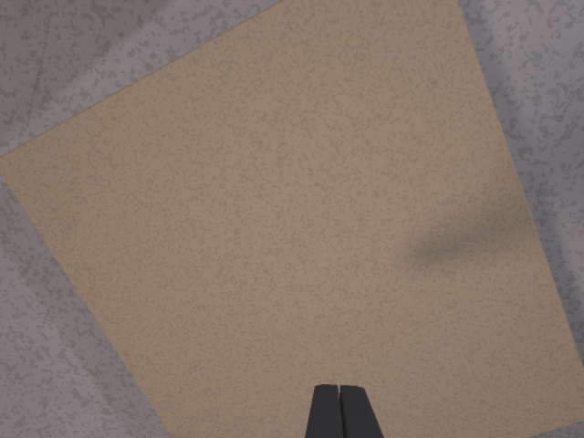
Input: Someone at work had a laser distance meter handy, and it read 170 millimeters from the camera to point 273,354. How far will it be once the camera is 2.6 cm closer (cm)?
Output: 14.4 cm
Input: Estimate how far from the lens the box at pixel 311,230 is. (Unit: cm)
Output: ~15.4 cm
